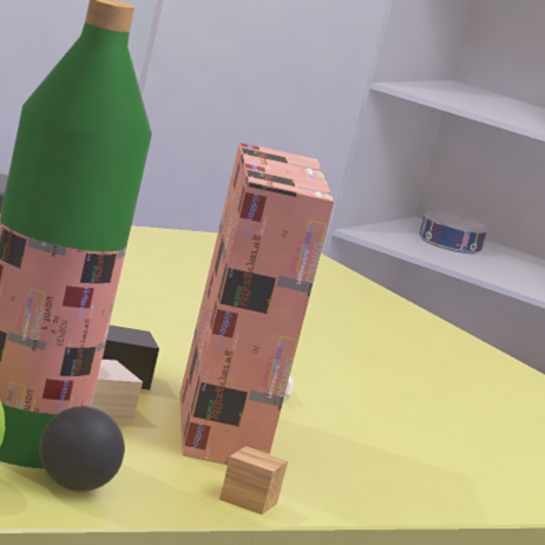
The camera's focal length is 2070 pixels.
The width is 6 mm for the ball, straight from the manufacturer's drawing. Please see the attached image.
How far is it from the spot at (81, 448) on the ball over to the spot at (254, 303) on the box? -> around 19 cm
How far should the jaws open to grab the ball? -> Roughly 6 cm. The 6 mm figure must have the wrong number or unit.
